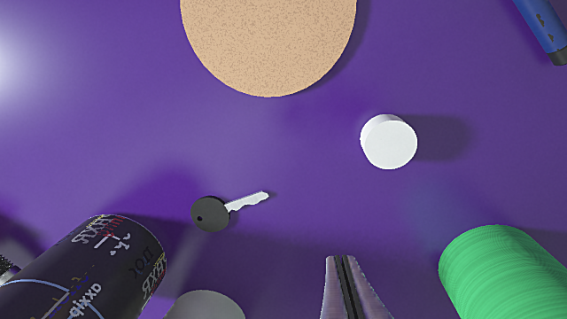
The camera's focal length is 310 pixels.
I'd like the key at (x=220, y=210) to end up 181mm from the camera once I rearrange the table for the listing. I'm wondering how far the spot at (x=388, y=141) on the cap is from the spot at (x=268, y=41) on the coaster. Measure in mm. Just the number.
88
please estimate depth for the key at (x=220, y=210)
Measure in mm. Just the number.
217
